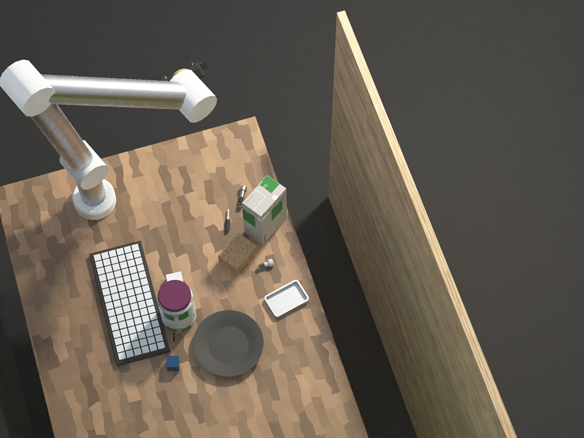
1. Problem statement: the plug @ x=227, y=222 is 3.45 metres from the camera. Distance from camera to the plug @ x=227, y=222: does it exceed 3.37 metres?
yes
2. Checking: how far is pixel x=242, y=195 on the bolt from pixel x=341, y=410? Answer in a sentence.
Going straight from pixel x=242, y=195 on the bolt to pixel x=341, y=410 covers 0.63 metres.
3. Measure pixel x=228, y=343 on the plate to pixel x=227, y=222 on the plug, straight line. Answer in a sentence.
Pixel x=228, y=343 on the plate and pixel x=227, y=222 on the plug are 0.33 metres apart.
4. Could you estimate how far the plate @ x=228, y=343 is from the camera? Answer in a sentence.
Relative to the camera, the plate @ x=228, y=343 sits at a depth of 3.31 metres.
